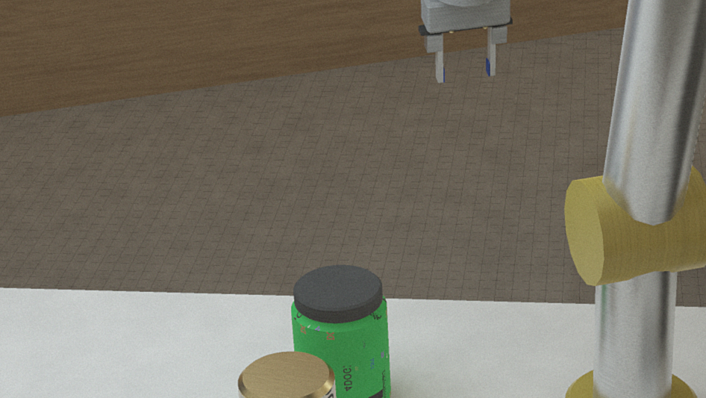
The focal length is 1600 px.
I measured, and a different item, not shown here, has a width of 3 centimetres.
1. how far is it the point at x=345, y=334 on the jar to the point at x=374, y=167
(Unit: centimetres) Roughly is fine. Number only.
185
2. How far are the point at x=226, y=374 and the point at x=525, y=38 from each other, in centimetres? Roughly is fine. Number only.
238
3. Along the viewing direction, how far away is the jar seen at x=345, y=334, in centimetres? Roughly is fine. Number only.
130
